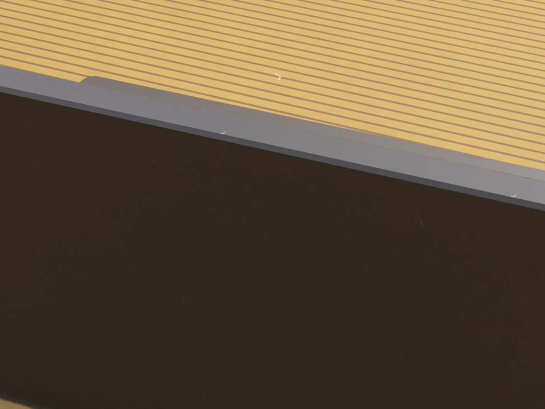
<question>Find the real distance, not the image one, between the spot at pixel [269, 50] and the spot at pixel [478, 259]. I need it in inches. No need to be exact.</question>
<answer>The vector from the spot at pixel [269, 50] to the spot at pixel [478, 259] has a length of 16 inches.</answer>
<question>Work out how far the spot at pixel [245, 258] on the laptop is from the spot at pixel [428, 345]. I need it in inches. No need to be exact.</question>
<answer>The segment joining the spot at pixel [245, 258] on the laptop and the spot at pixel [428, 345] has a length of 2 inches.</answer>
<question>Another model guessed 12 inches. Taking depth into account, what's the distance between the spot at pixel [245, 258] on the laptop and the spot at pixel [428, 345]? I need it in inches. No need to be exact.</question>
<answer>In the real scene, the spot at pixel [245, 258] on the laptop and the spot at pixel [428, 345] are separated by 2 inches, point to point.</answer>
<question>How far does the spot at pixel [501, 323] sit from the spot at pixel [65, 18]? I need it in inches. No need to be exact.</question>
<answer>As the crow flies, the spot at pixel [65, 18] to the spot at pixel [501, 323] is 18 inches.</answer>
